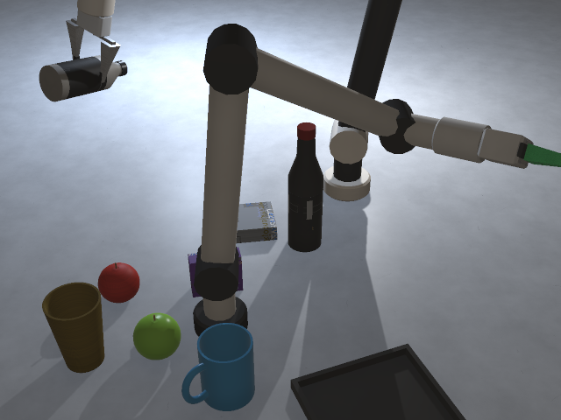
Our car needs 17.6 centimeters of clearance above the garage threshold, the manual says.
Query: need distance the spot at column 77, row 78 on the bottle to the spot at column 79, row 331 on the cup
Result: Straight-line distance, the spot at column 77, row 78 on the bottle to the spot at column 79, row 331 on the cup: 52.5 centimeters.
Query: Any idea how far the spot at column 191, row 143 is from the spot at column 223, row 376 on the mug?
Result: Between the spot at column 223, row 376 on the mug and the spot at column 191, row 143, the distance is 75.6 centimeters.
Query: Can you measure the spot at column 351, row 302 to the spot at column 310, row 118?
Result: A straight line from the spot at column 351, row 302 to the spot at column 310, row 118 would be 65.1 centimeters long.
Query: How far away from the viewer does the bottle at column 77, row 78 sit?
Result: The distance from the camera to the bottle at column 77, row 78 is 123.5 centimeters.
